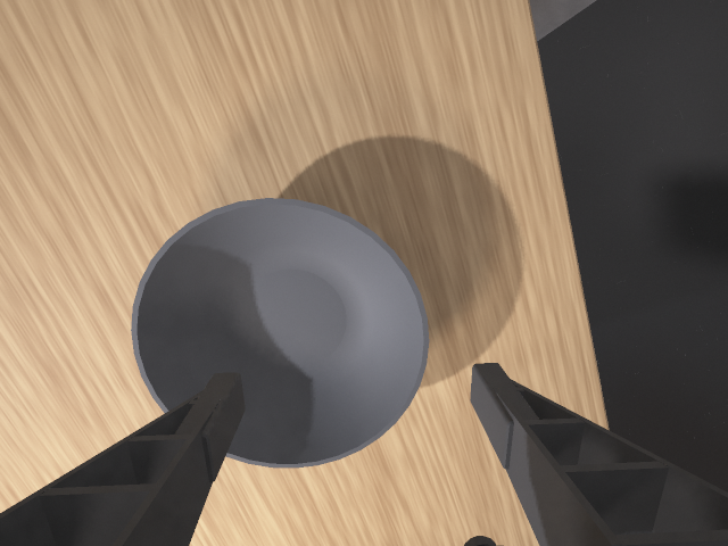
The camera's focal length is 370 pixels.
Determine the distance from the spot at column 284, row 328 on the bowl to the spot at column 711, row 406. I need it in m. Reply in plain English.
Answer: I'd say 1.52 m.
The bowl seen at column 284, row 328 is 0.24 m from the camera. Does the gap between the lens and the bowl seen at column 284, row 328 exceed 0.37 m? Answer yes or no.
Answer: No
